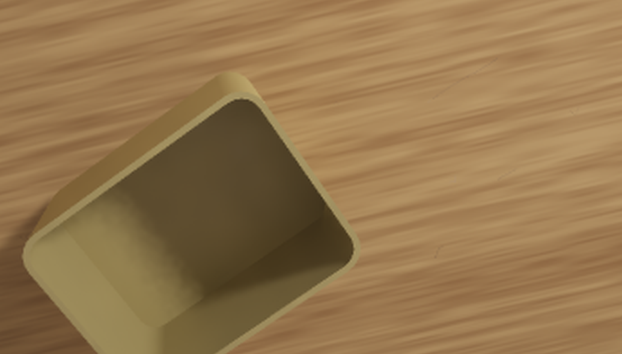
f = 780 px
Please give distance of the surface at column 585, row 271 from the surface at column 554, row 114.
3 inches.
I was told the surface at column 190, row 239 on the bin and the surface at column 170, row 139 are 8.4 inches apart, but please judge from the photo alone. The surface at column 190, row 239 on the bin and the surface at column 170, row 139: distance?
3.2 inches.
